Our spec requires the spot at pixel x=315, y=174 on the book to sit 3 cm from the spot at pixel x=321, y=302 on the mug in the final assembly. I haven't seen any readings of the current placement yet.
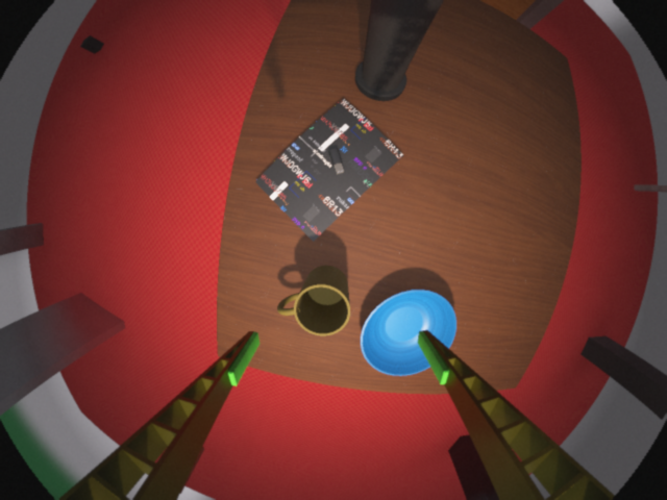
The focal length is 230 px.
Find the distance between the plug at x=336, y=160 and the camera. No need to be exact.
34 cm, roughly.

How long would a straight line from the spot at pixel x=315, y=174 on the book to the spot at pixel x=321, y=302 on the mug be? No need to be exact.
They're about 22 cm apart.

